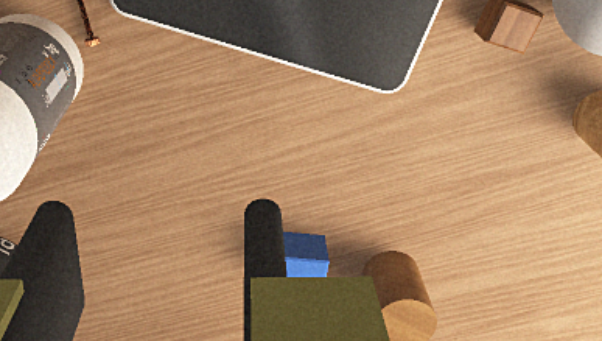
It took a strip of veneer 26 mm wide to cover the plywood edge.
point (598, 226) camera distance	379 mm
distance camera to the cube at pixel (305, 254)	351 mm
